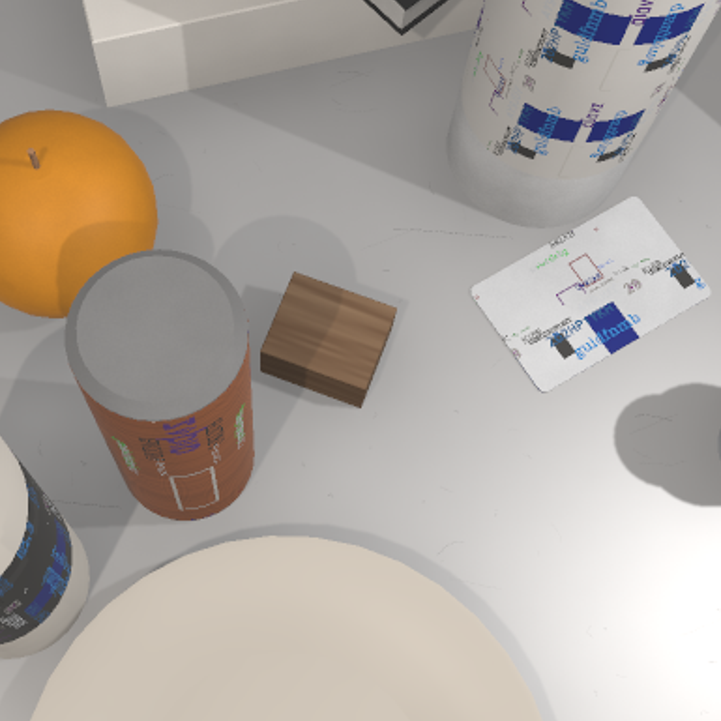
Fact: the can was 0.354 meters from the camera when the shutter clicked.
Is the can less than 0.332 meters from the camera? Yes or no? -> No
